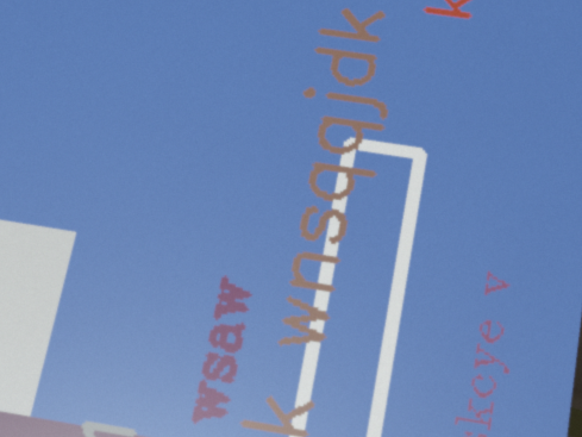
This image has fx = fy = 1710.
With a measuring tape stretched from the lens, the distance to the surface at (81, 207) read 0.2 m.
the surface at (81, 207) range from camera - 0.2 m
